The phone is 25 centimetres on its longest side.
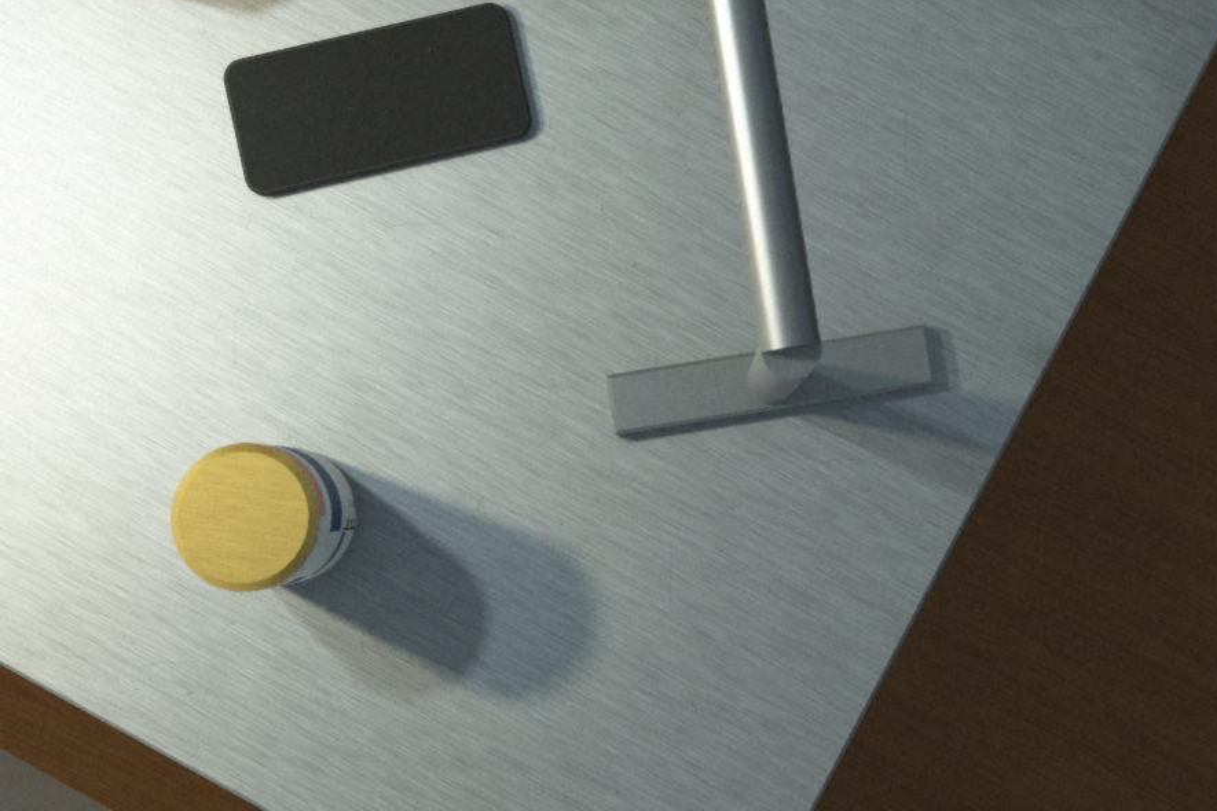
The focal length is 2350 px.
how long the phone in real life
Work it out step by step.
Real size = 25.0 cm (given)
So the length is 25.0 cm.
